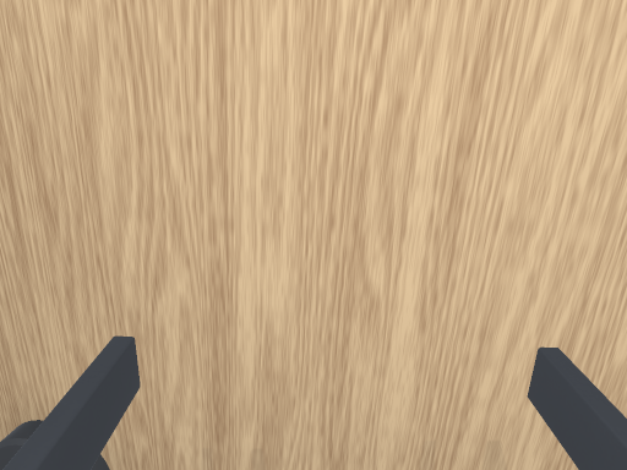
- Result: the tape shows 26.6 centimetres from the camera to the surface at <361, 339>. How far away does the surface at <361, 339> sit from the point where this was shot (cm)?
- 26.6 centimetres
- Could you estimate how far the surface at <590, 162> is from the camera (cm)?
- 20.6 centimetres
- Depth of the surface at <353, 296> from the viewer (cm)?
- 25.7 centimetres
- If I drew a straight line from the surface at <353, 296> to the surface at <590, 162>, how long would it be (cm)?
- 14.2 centimetres
